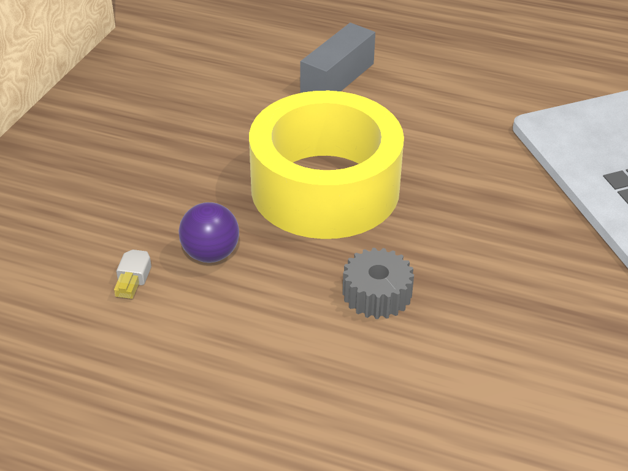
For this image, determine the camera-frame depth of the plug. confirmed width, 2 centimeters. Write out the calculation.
True span = 2.0 cm (given)
Opposite edges: (117, 268), (145, 279)
Apparent span = sqrt((145 - 117)^2 + (279 - 268)^2) = 30 px
Focal length ≈ 1050 px
Distance from the camera = focal length * true span / apparent span = 1050 * 2.0 / 30 = 70.0 cm
